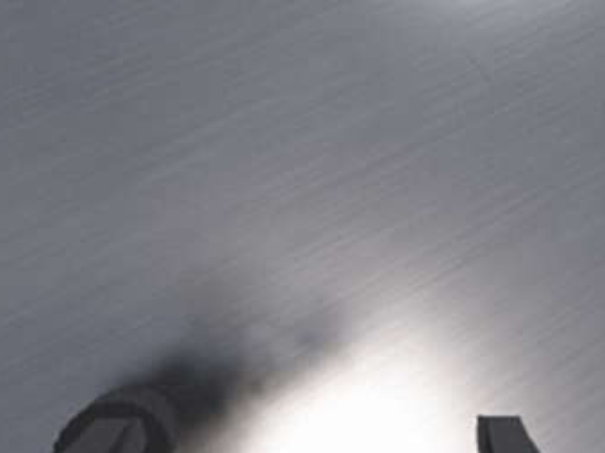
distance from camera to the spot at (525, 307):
21 cm.
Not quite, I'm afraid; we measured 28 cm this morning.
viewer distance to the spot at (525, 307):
28 cm.
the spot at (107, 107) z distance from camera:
27 cm.
